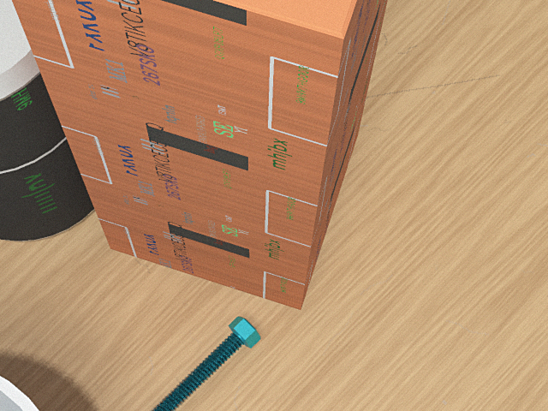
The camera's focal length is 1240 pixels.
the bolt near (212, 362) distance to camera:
15.9 inches
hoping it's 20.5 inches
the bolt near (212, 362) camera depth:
15.9 inches
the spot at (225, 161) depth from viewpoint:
11.7 inches
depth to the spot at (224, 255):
15 inches
